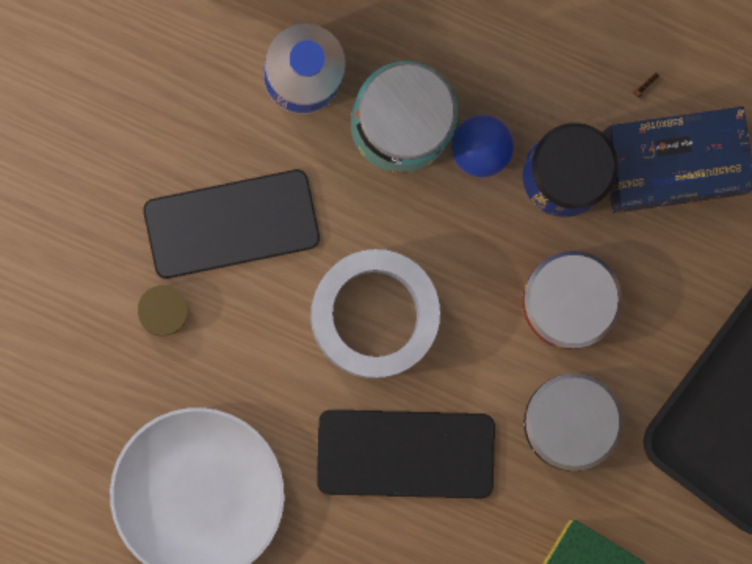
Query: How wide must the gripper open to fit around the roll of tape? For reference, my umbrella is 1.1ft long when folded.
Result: roughly 0.4ft
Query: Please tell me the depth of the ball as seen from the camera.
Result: The depth is 12.5ft.
